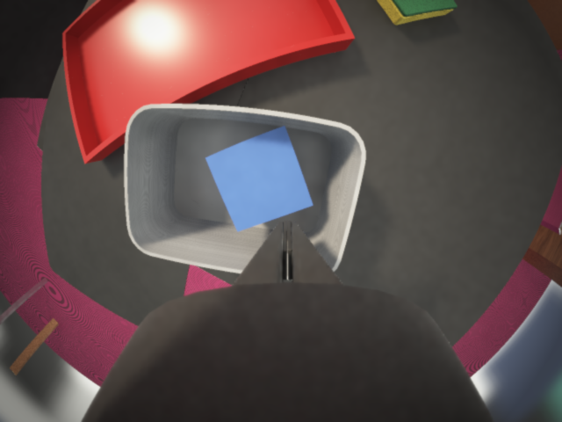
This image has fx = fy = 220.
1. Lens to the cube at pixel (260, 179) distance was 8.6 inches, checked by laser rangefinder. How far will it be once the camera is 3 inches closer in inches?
5.6 inches
